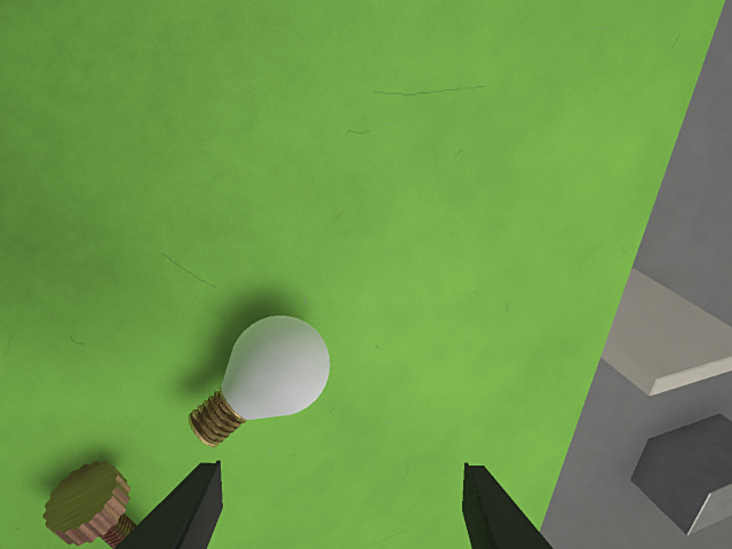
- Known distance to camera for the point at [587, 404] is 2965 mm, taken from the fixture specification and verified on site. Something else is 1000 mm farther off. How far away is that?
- 3965 mm.
